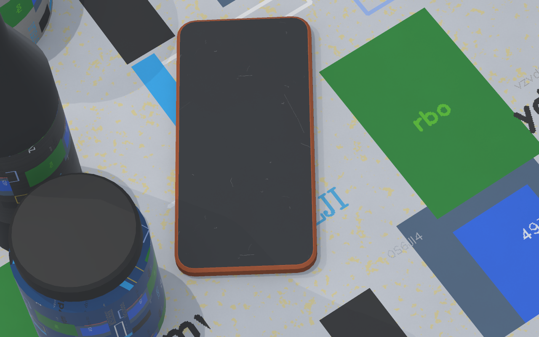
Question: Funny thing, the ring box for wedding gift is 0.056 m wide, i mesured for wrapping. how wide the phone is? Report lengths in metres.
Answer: 0.077

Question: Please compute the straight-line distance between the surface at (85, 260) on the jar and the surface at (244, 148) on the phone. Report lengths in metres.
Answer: 0.16

